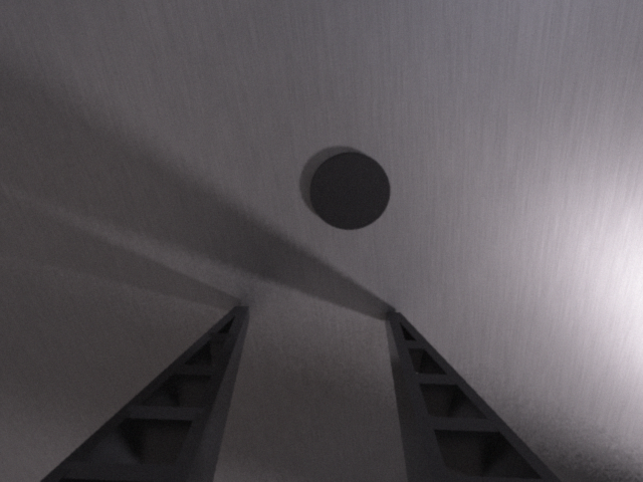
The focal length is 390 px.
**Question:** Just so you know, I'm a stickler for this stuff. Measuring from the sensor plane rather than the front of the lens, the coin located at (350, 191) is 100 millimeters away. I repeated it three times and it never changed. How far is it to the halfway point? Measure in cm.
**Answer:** 5 cm.

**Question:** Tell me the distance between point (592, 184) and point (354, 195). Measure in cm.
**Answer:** 6 cm.

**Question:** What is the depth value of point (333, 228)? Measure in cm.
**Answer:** 10.7 cm.

